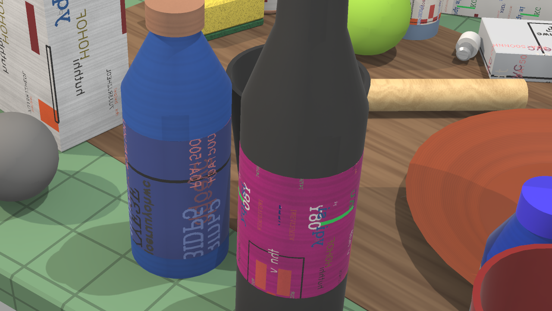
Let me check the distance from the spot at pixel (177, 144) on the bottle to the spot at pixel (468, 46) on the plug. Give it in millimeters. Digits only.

363

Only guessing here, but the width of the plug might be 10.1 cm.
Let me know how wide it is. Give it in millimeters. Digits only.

19

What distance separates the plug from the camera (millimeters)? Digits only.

715

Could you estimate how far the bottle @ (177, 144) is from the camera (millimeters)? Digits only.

436

